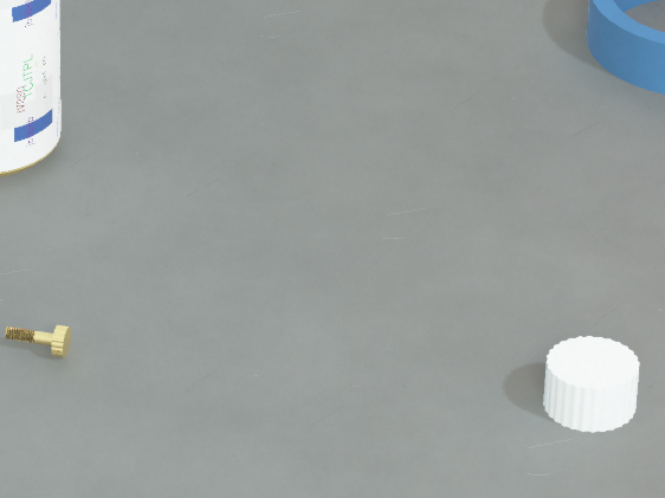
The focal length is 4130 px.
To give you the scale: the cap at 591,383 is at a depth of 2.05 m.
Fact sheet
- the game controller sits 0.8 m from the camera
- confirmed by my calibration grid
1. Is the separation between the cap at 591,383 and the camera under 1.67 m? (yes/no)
no
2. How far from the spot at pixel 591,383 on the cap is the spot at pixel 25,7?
I get 0.38 m.
